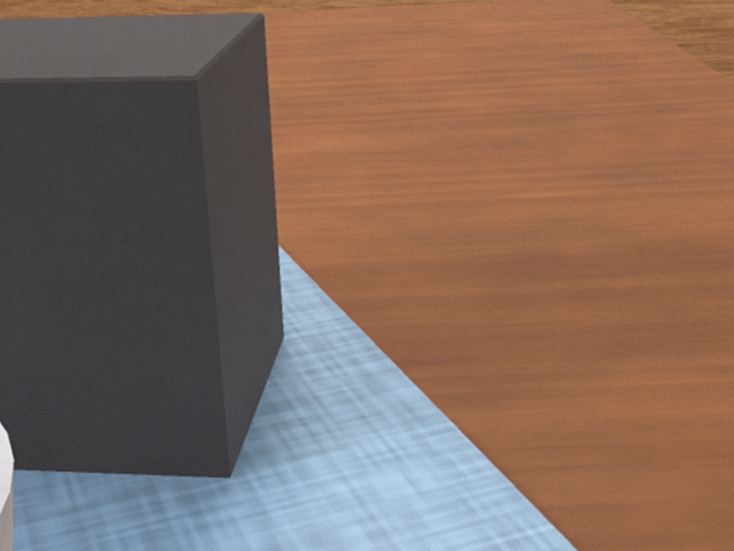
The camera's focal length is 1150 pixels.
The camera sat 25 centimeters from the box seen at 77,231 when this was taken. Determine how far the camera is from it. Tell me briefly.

25 centimeters, going by the figure you gave.

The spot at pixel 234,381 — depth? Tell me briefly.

27.4 centimeters.

